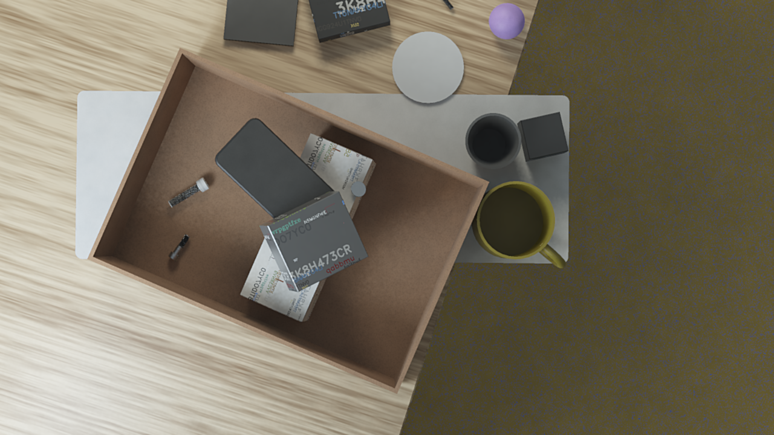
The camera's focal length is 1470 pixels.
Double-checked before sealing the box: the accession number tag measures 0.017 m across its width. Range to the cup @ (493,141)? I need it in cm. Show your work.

True span: about 6.7 cm
Edge pixels: (465, 141), (520, 141)
Span in pixels = 520 - 465 = 55 px
Distance from the camera = focal length * true span / span in pixels = 1470 * 6.7 / 55 = 179.1 cm
